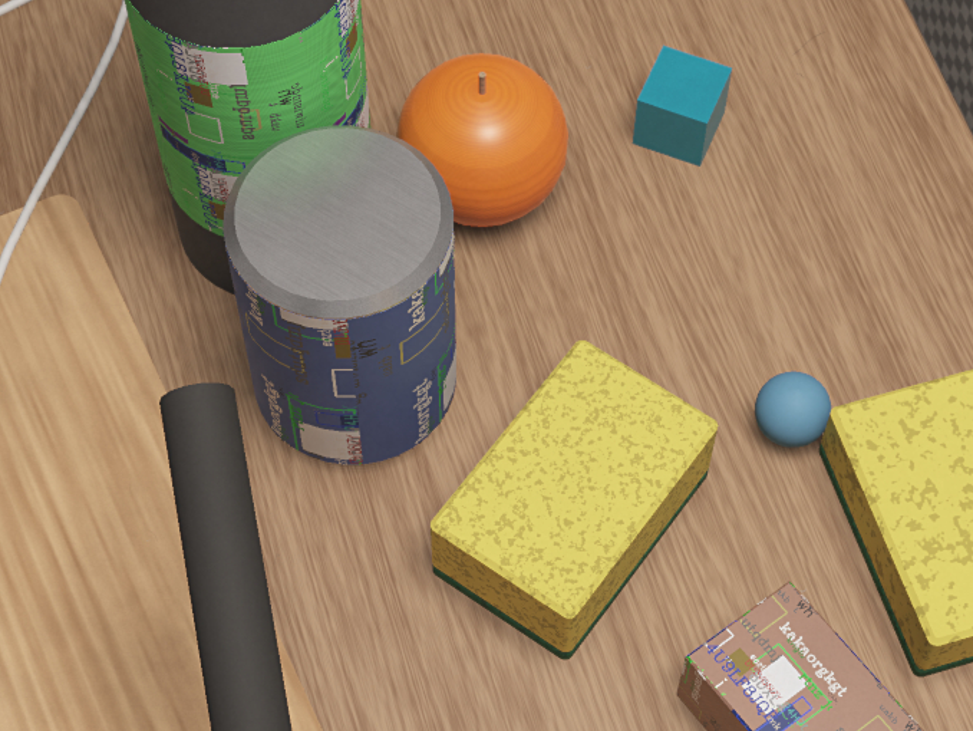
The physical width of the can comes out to 7 centimeters.
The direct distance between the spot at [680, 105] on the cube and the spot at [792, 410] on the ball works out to 13 centimeters.
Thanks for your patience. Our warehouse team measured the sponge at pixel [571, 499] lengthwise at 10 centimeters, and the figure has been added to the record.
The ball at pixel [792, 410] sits 75 centimeters from the camera.
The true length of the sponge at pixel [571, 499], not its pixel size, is 10 centimeters.
